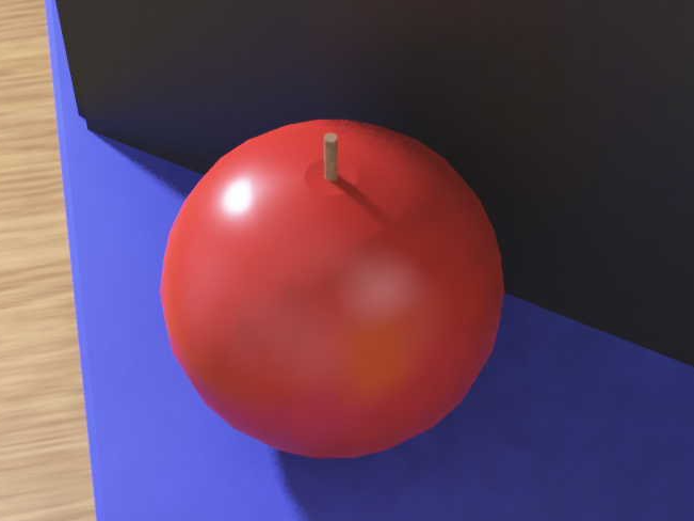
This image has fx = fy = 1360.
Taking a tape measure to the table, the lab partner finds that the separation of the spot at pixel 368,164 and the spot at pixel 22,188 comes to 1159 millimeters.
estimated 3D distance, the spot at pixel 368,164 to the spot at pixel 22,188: 1159 millimeters
